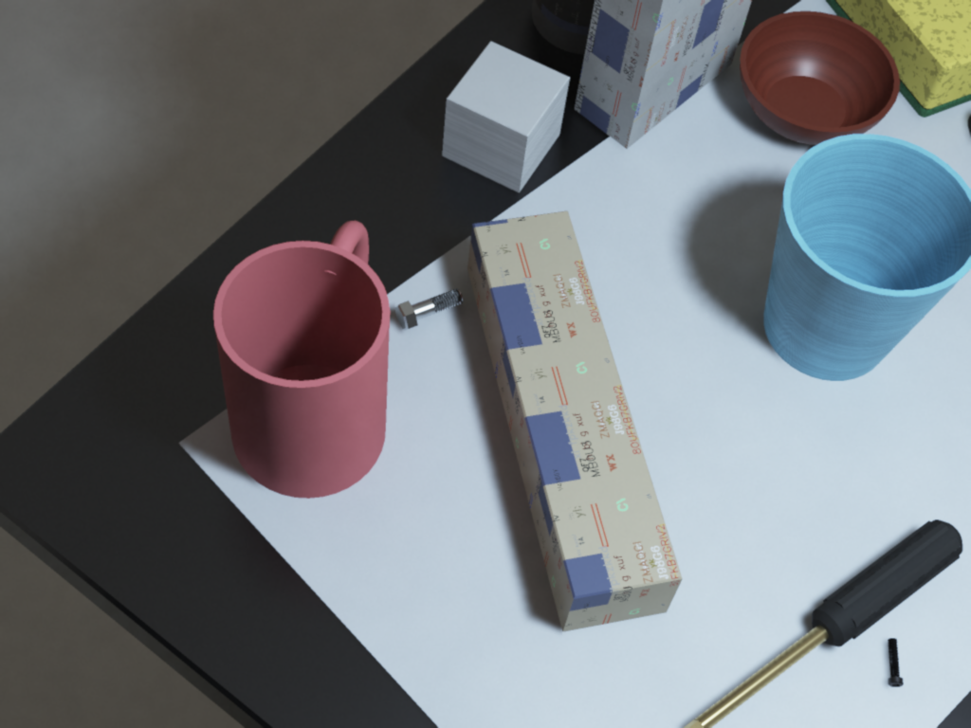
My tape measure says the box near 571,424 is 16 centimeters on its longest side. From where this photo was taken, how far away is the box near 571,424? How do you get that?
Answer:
True span: about 16.0 cm (from the question)
Edges: (520, 217), (626, 619)
Span in the image = sqrt((626 - 520)^2 + (619 - 217)^2) = 416 px
Focal length: about 1480 px
Depth = focal length * true span / span in the image = 1480 * 16.0 / 416 = 56.9 cm
